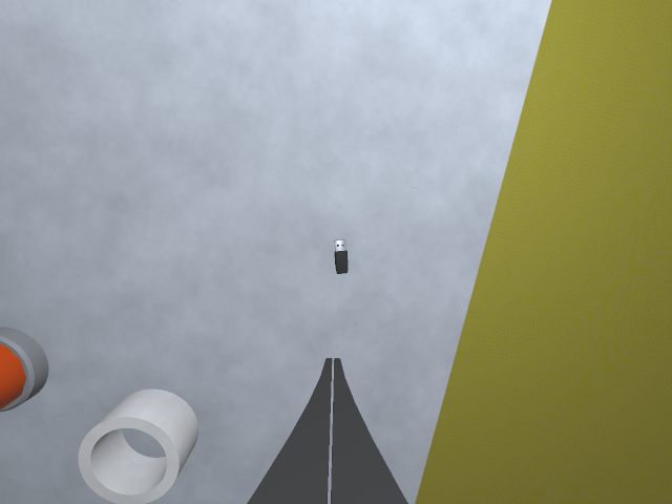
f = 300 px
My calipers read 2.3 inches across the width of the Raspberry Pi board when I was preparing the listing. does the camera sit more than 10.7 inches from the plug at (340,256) yes
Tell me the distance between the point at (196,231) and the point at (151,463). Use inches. 10.9 inches
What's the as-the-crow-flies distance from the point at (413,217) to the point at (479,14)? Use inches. 8.5 inches
